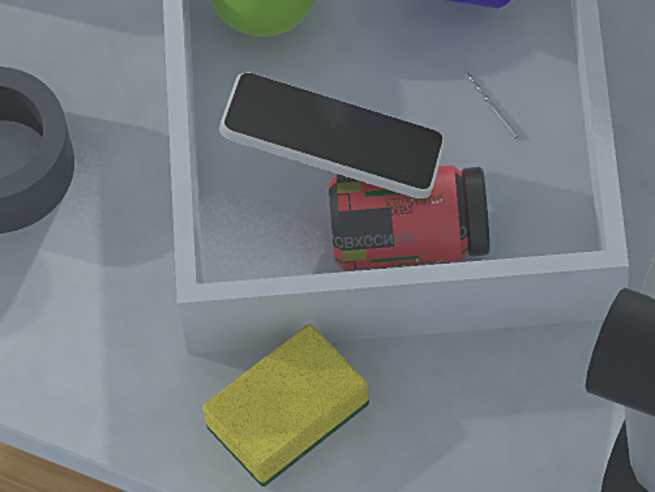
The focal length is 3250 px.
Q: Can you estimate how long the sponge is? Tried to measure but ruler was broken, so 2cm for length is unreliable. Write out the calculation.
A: Distance ≈ 216.7 cm
Opposite edges: (228, 450), (344, 359)
Apparent span = √((344 - 228)² + (450 - 359)²) = 147 px
Real span = distance · apparent span / focal length = 216.7 · 147 / 3250 = 9.8 cm
